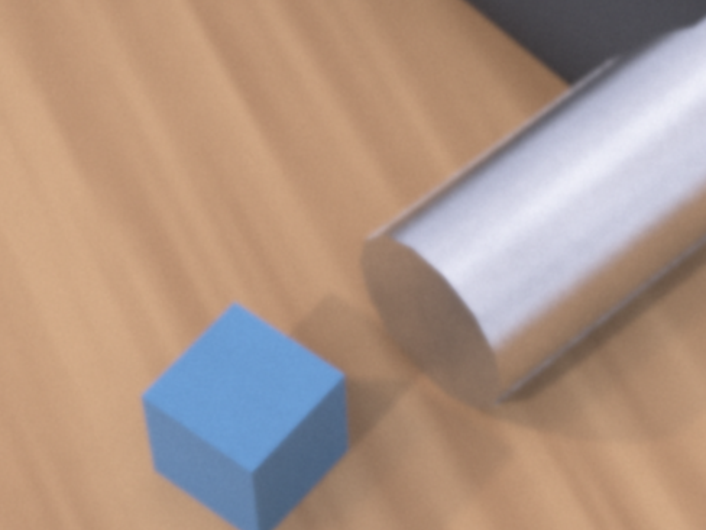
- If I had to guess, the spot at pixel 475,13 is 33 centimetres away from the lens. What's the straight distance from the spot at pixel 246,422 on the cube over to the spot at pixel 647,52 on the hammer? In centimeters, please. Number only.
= 7.4
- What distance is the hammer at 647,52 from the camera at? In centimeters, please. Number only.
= 32.7
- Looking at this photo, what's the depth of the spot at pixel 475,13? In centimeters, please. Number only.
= 36.4
